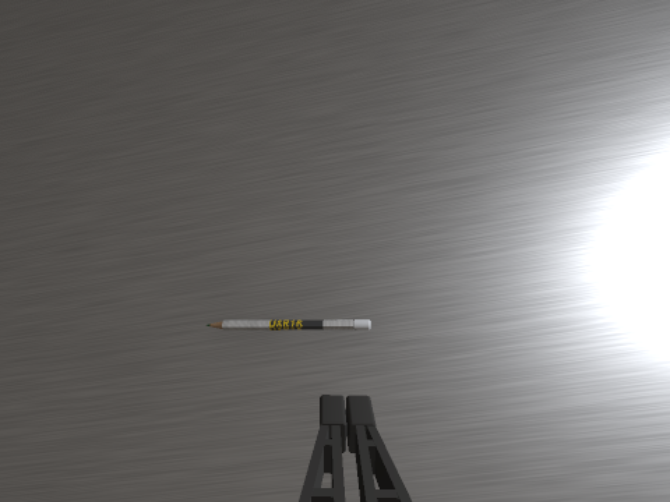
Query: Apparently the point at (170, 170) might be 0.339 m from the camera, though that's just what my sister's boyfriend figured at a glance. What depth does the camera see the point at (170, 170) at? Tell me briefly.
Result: The scene depth at the point at (170, 170) is 0.398 m.
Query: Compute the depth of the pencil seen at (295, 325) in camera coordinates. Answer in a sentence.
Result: Along the camera's viewing axis, the pencil seen at (295, 325) is 0.315 m out.
